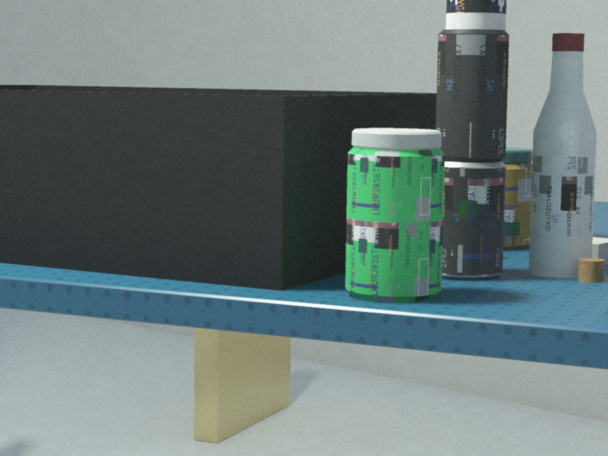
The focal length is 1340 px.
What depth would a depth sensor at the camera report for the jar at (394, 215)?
110.9 cm

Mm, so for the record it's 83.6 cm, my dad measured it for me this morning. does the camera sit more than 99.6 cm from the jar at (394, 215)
No

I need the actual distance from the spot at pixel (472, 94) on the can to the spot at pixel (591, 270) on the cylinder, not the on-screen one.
14.9 cm

